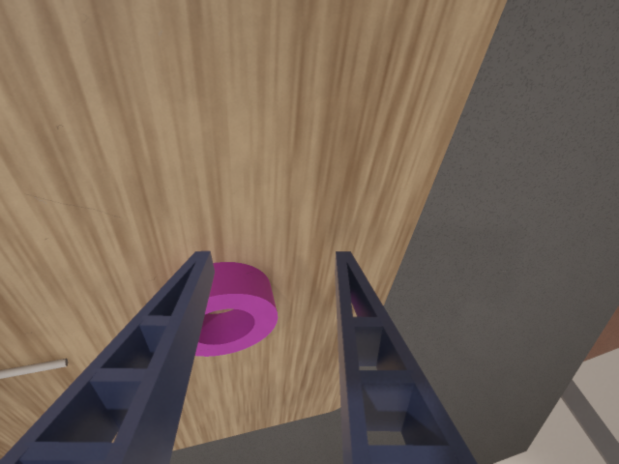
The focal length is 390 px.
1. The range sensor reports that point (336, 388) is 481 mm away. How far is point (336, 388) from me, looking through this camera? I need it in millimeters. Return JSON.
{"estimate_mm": 481}
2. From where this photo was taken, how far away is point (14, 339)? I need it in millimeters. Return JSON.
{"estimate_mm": 264}
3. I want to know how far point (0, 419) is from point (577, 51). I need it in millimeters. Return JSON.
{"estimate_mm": 493}
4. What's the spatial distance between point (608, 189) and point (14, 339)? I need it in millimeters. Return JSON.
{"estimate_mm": 460}
